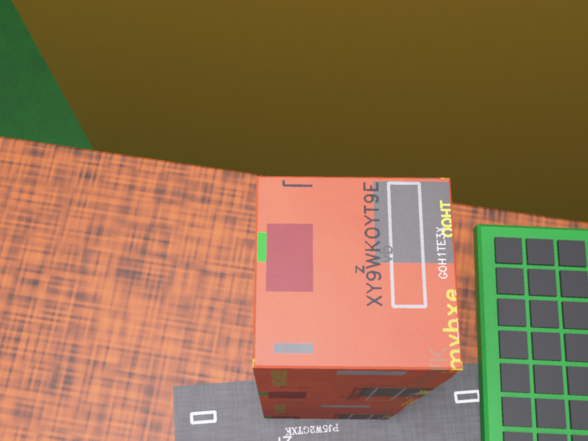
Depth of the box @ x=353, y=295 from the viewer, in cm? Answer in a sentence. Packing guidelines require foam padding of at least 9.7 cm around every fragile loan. The distance between the lens and the box @ x=353, y=295 is 27.3 cm.
